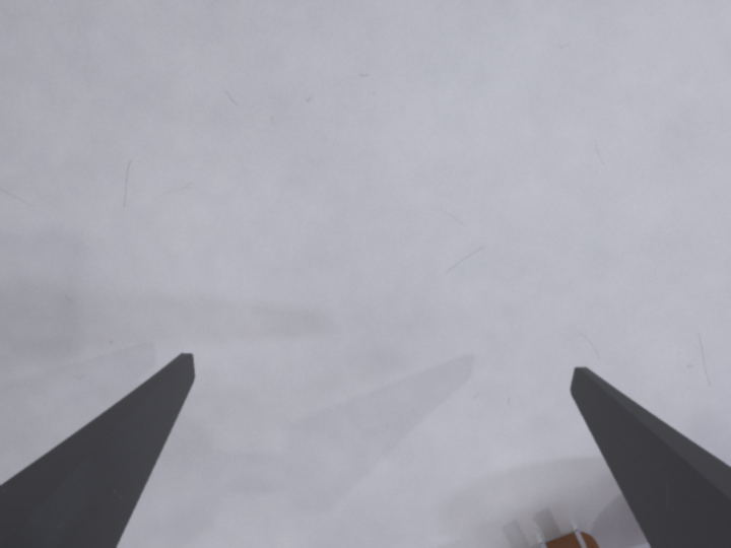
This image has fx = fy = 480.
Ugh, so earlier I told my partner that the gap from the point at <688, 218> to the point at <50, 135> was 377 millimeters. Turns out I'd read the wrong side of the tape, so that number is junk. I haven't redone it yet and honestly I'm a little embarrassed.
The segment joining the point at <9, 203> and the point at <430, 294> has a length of 130 millimeters.
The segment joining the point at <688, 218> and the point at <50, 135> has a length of 188 millimeters.
